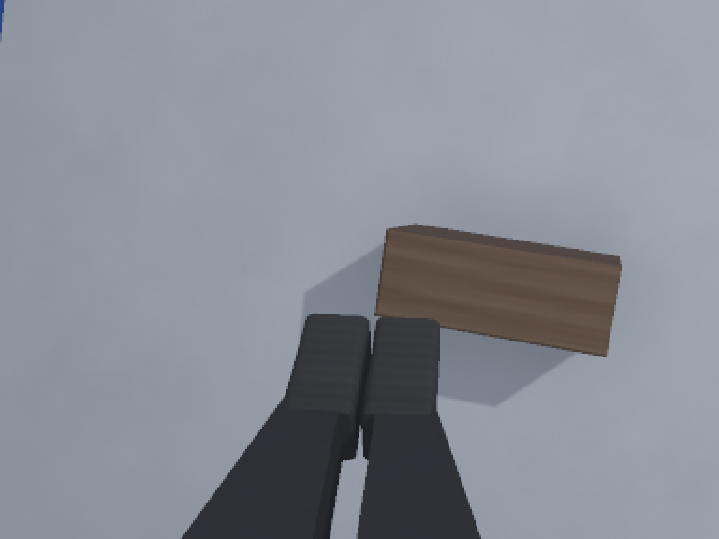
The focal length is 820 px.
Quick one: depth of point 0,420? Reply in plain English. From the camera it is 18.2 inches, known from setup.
The depth is 18.2 inches.
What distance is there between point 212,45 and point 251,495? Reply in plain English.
I get 13 inches.
